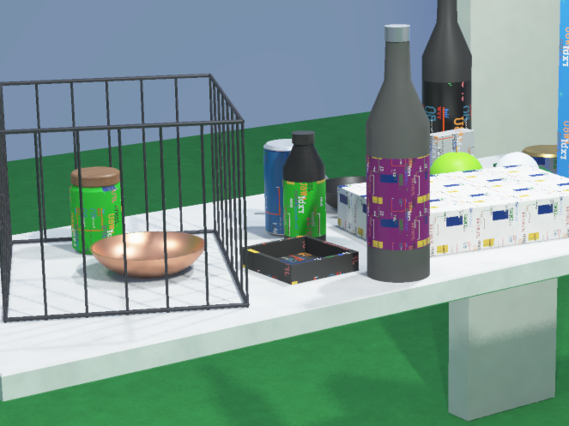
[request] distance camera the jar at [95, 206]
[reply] 2.05m
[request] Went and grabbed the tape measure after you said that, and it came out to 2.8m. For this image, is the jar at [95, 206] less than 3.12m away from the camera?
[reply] Yes
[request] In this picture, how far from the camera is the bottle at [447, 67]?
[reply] 3.32m
